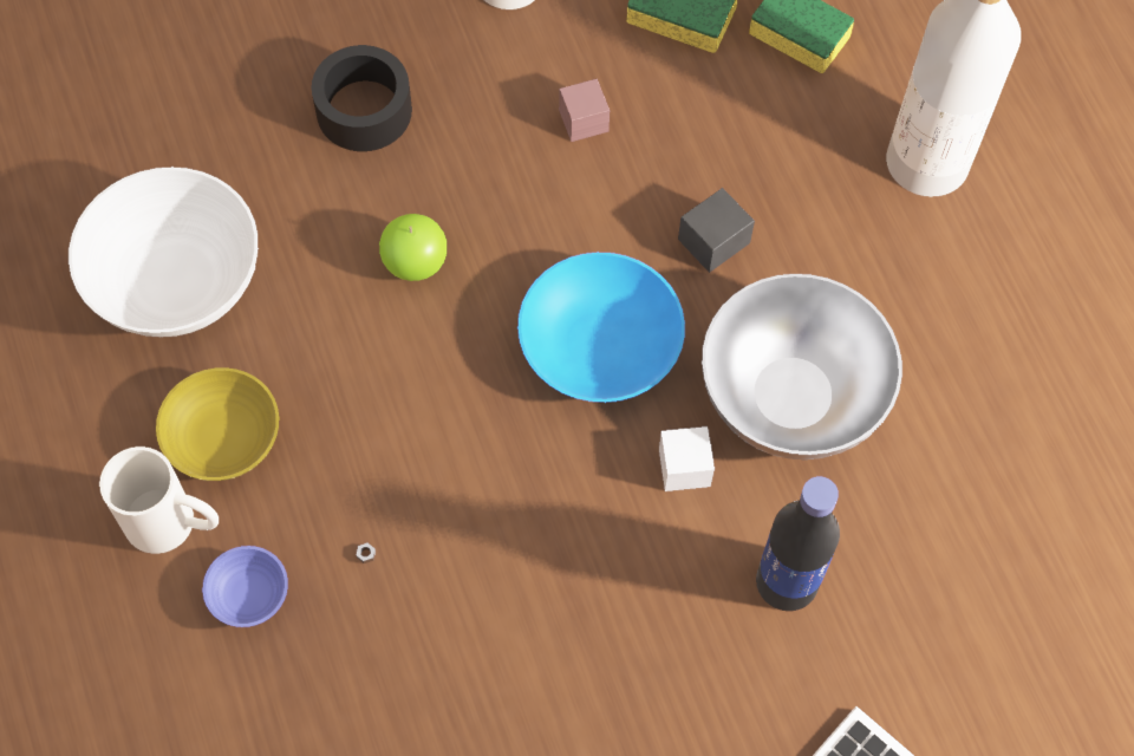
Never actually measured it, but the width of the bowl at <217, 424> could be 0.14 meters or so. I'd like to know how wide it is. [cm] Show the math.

Distance from the camera ≈ 180.0 cm
Edge pixels: (156, 424), (278, 424)
Size in the image = 278 - 156 = 122 px
Focal length ≈ 1850 px
Physical size = distance from the camera * size in the image / focal length = 180.0 * 122 / 1850 = 11.9 cm
